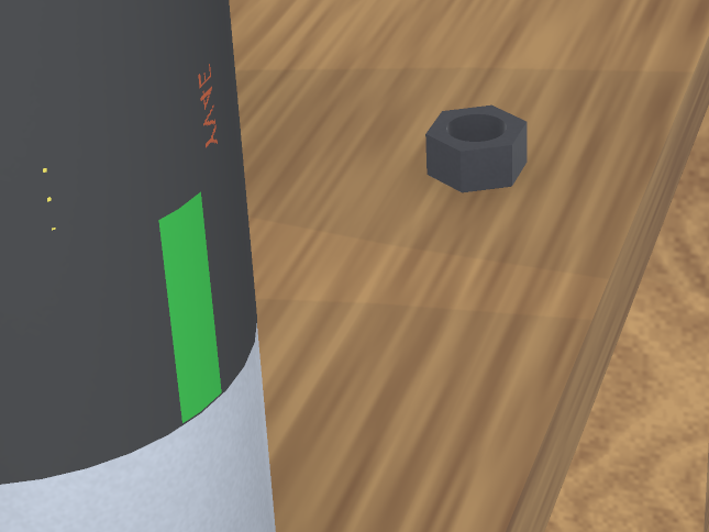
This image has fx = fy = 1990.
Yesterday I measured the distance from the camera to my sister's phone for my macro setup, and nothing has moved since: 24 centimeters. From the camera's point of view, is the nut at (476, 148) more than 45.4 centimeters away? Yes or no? No
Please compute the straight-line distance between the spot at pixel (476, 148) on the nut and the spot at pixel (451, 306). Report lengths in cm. 3.9 centimeters
